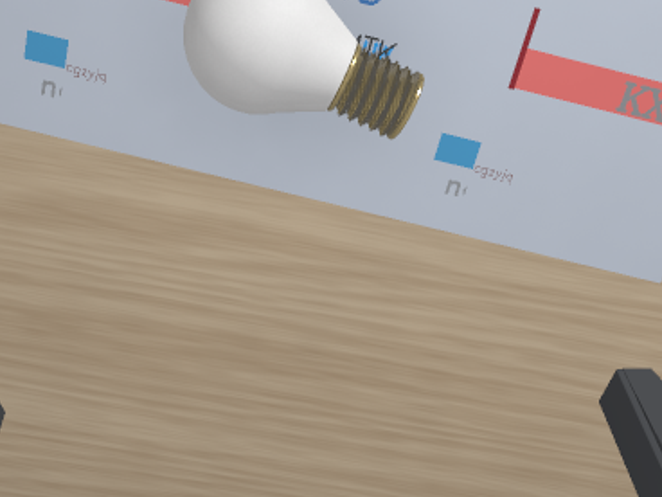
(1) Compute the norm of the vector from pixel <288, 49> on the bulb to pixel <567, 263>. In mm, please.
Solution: 153
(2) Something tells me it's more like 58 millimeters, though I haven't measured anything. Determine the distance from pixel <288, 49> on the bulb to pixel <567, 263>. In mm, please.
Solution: 153
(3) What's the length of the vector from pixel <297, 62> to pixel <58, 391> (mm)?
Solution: 188
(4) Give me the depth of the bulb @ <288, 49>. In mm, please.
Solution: 206
